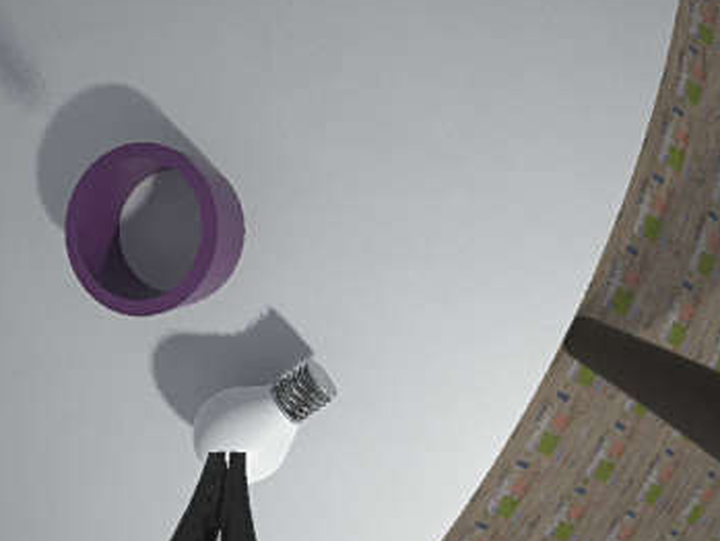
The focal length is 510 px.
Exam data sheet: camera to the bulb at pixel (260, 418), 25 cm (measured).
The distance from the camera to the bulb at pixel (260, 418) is 25 cm.
